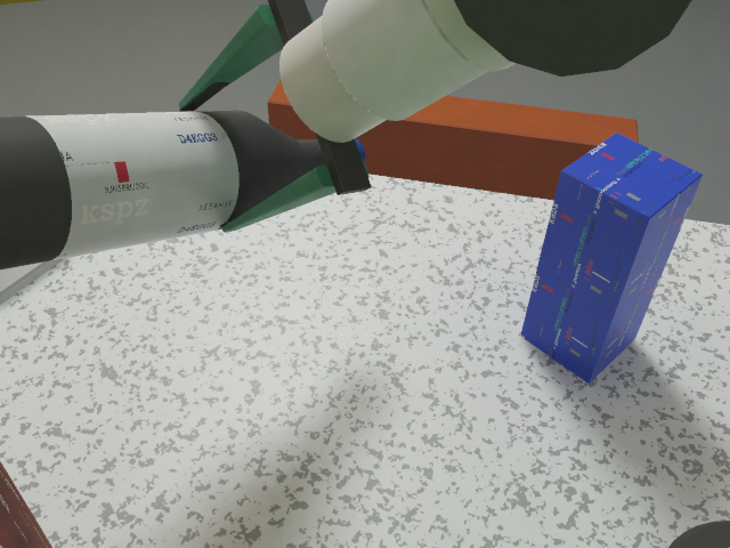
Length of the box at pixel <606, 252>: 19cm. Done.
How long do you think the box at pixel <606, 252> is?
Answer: 19cm
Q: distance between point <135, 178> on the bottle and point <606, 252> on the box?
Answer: Roughly 32.5cm
